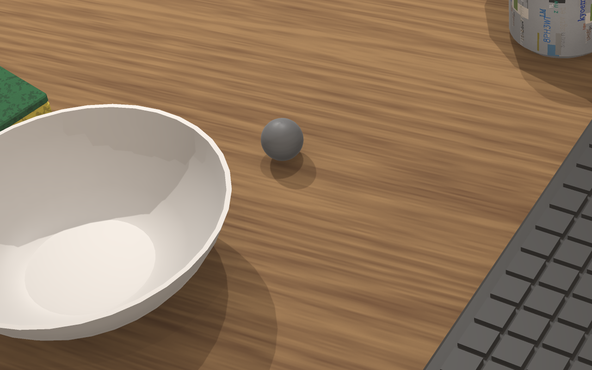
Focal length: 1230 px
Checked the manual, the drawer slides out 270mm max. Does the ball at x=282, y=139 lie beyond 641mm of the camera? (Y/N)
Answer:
Y
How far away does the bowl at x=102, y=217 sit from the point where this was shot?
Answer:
Roughly 750mm from the viewpoint.
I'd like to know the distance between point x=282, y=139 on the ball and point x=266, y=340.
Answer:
Roughly 144mm in a straight line.
